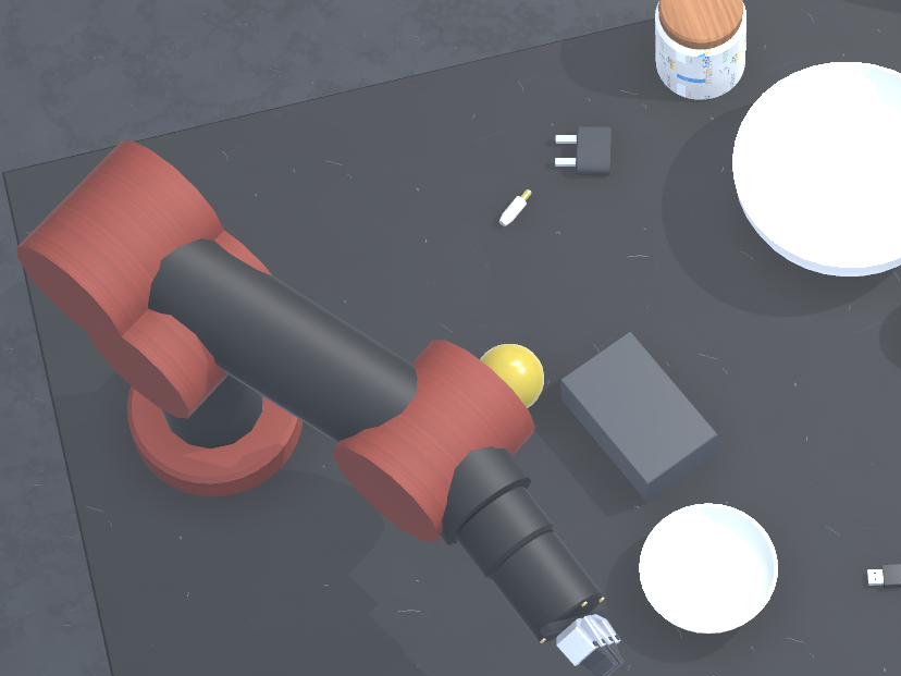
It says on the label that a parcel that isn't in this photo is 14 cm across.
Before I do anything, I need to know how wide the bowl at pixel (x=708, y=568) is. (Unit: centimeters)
11 centimeters

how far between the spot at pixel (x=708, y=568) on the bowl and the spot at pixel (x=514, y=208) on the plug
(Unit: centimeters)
36 centimeters

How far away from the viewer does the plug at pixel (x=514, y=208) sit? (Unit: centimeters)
297 centimeters

